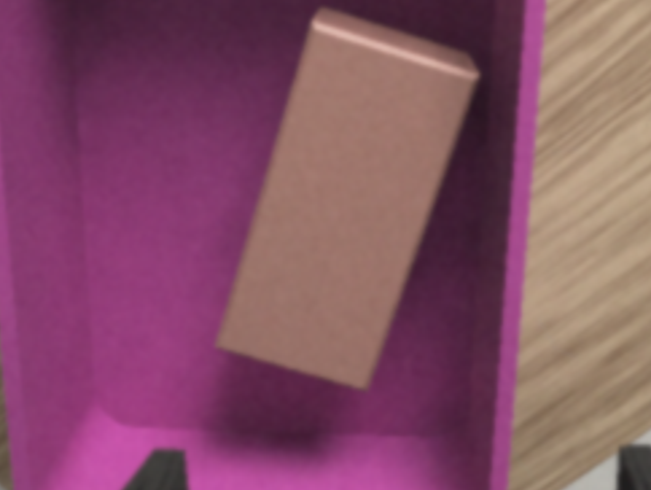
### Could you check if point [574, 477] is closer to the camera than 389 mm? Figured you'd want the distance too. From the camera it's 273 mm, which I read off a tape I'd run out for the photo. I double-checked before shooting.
yes

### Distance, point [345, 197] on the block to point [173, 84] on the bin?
Straight-line distance, point [345, 197] on the block to point [173, 84] on the bin: 60 mm.

